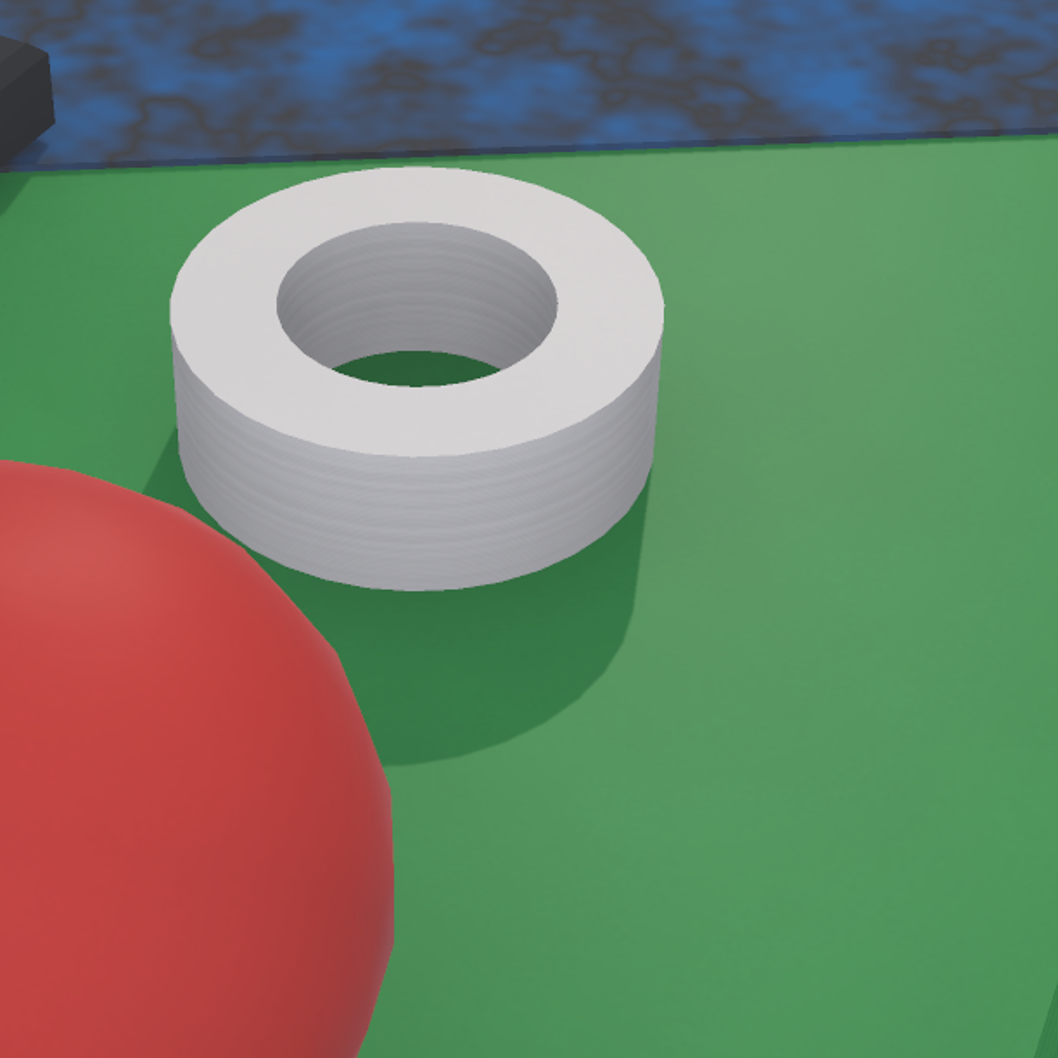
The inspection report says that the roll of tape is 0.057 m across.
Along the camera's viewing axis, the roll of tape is 0.294 m out.
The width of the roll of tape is 0.057 m.
